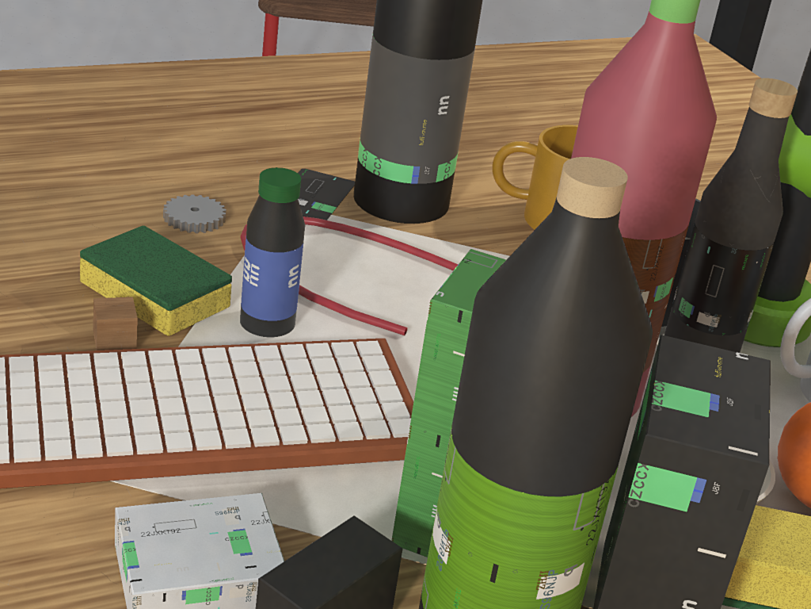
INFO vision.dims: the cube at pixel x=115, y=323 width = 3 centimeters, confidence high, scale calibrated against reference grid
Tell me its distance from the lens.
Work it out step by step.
True size = 3.0 cm (from the question)
Edges: (94, 324), (136, 322)
Size in the image = √((136 − 94)² + (324 − 322)²) = 42 px
Focal length ≈ 1380 px
Distance from the camera = focal length × true size ÷ size in the image = 1380 × 3.0 ÷ 42 = 98.6 cm
